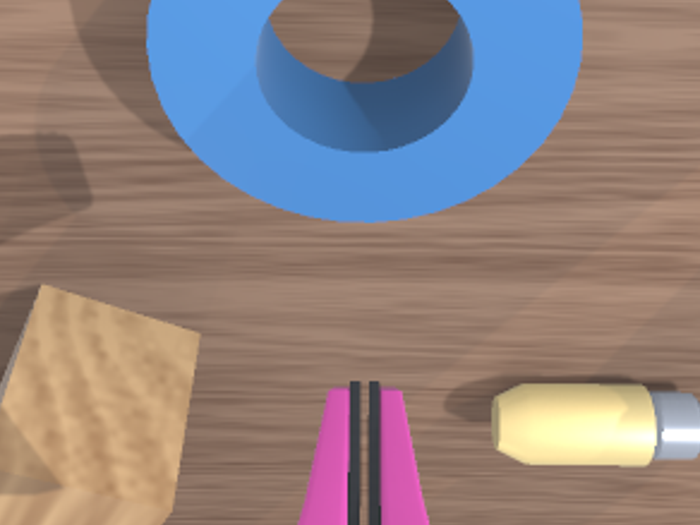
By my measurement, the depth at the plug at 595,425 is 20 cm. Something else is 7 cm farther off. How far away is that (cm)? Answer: 27
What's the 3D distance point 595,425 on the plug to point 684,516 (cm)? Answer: 9
